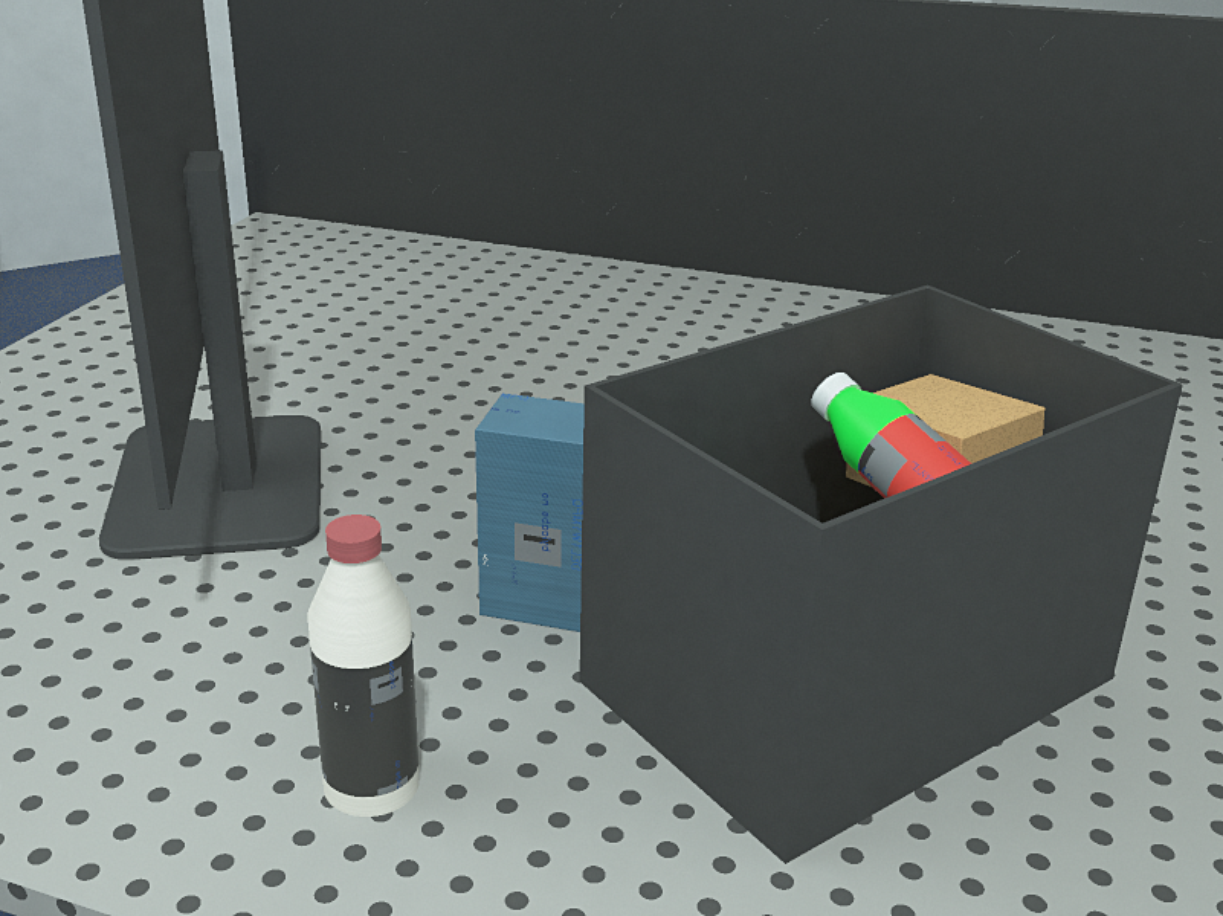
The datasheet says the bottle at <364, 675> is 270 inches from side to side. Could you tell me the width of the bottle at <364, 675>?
About 2.2 inches, going by the photo. Is 270 inches a typo?

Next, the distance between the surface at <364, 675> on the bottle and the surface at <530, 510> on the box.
8.4 inches

